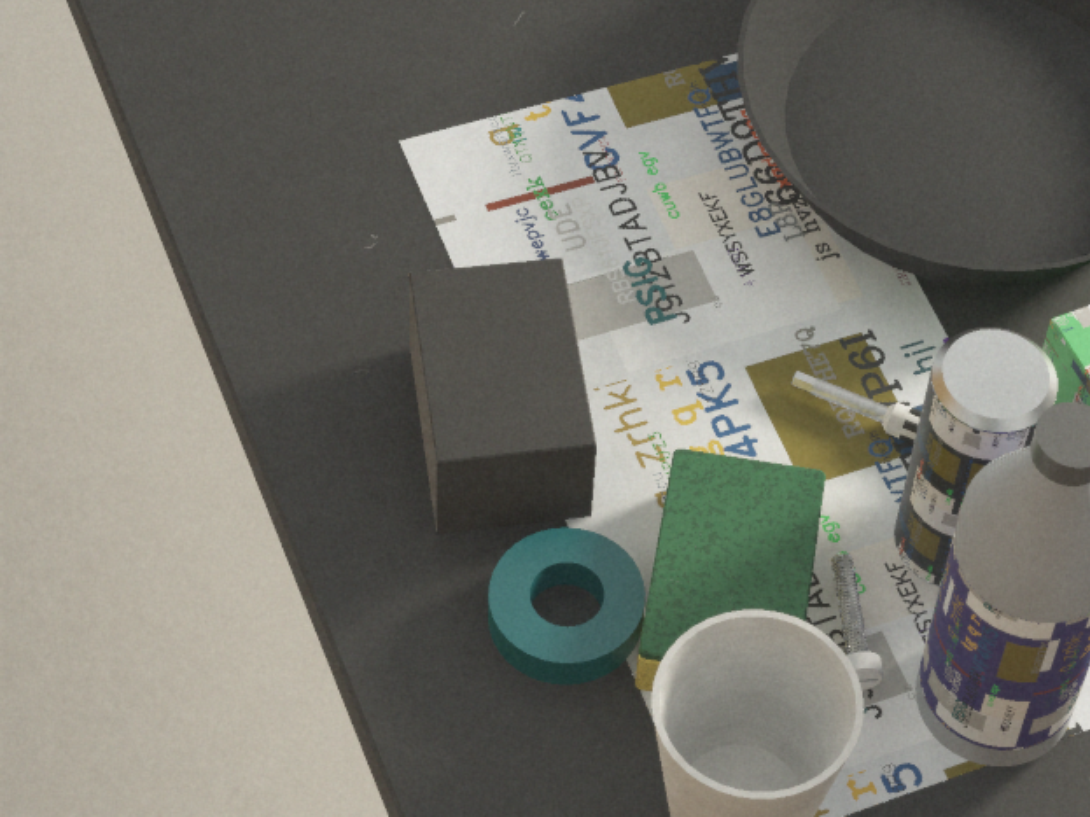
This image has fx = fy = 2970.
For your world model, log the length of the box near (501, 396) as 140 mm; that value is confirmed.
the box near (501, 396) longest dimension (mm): 140
